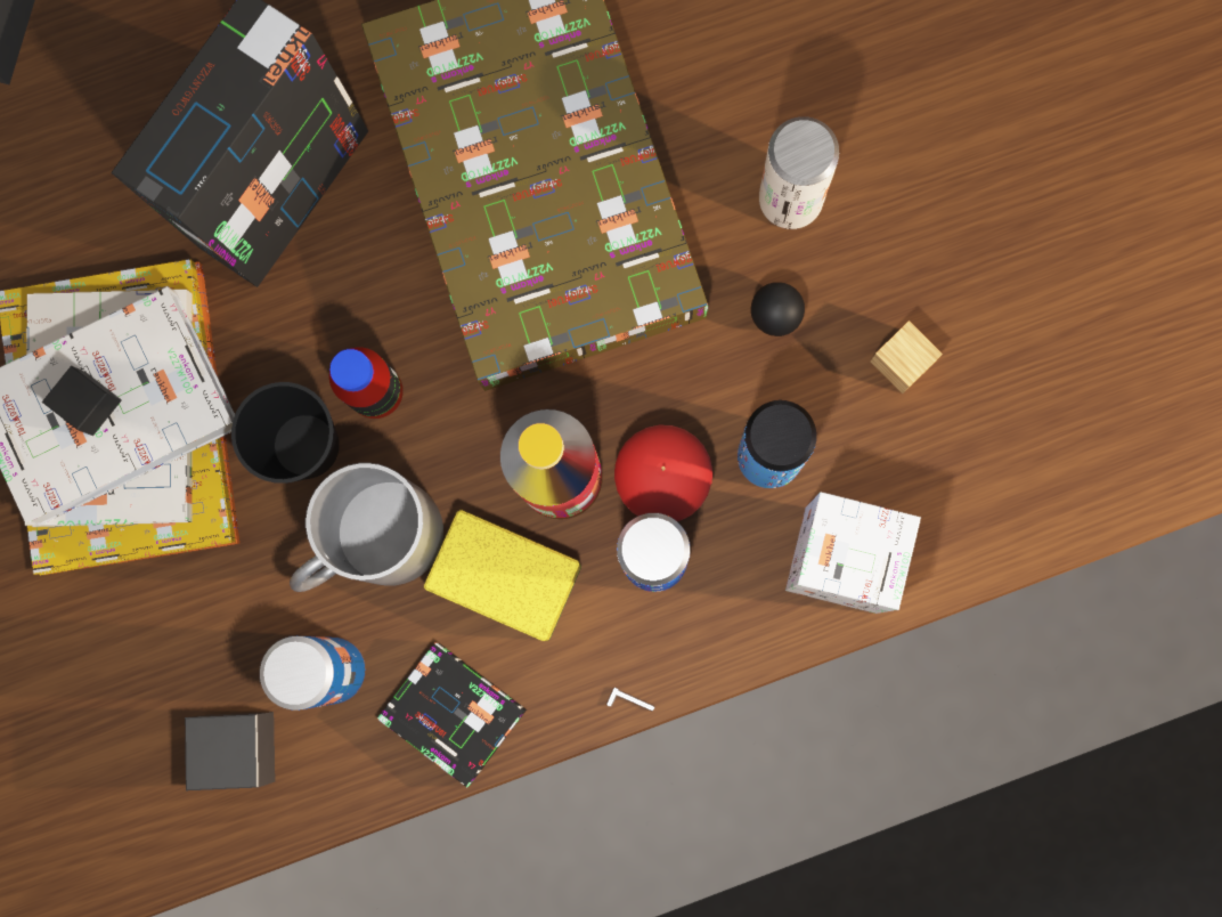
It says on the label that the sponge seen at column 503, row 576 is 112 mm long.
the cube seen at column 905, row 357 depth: 1373 mm
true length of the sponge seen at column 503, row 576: 112 mm
